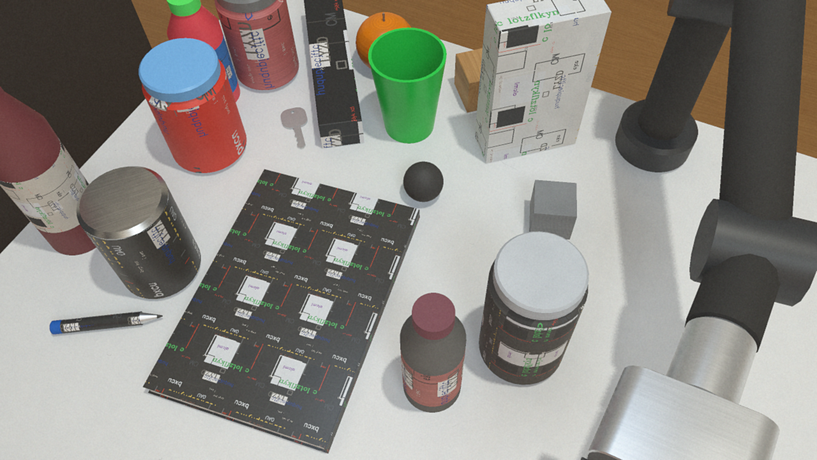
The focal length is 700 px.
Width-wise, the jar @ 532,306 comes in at 6.8 centimeters.
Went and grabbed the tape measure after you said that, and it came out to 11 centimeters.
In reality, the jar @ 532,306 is 11 centimeters wide.
